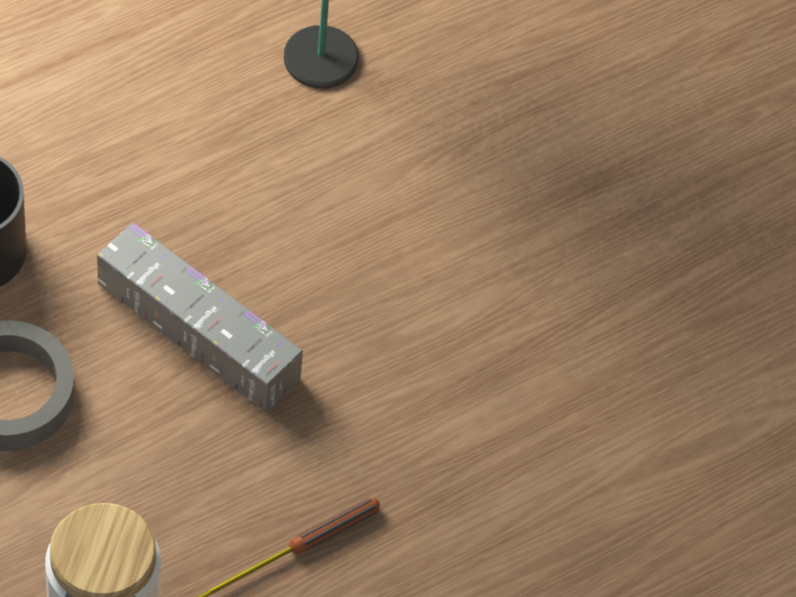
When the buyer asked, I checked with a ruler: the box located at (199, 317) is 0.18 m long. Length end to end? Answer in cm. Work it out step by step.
Real size = 18.0 cm, as given
Answer: 18.0 cm
